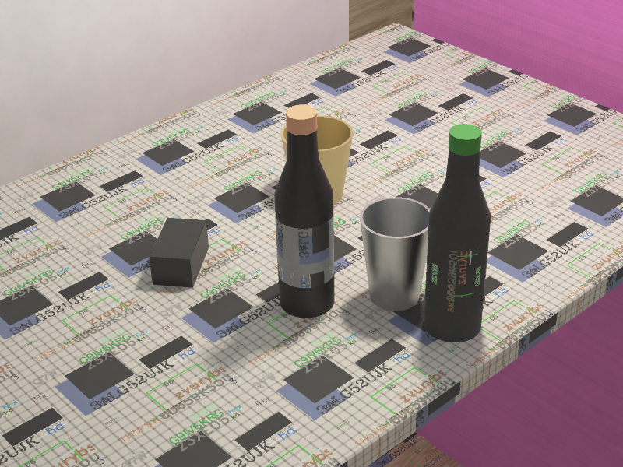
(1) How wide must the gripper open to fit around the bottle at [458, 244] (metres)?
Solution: 0.06 m.
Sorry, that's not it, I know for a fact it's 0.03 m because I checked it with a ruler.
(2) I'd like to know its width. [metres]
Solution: 0.03 m.
